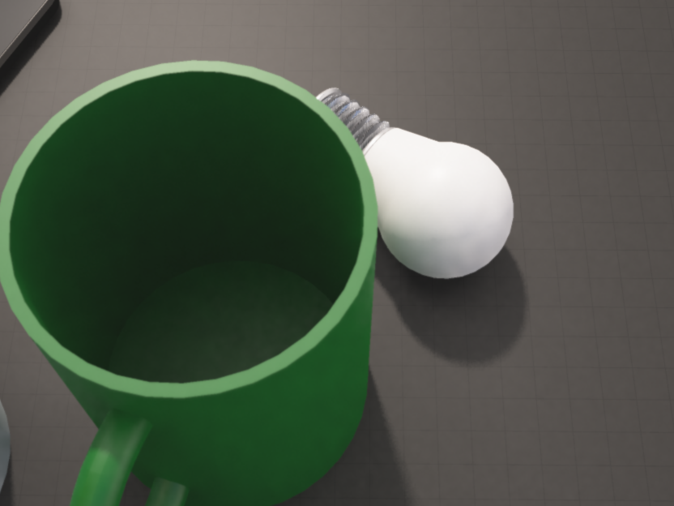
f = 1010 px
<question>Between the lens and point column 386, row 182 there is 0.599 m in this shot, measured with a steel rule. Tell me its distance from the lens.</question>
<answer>0.599 m.</answer>
